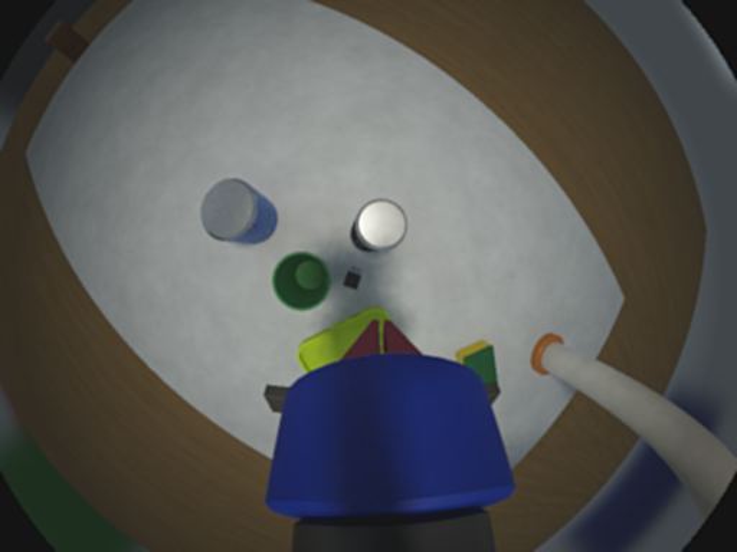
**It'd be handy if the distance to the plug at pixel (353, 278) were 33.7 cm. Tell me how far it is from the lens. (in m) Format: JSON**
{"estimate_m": 0.377}

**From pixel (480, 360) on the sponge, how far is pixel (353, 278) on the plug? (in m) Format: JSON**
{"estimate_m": 0.246}

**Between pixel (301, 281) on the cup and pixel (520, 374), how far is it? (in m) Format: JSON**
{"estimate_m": 0.458}

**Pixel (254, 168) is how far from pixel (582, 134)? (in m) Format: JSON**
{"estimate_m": 1.852}

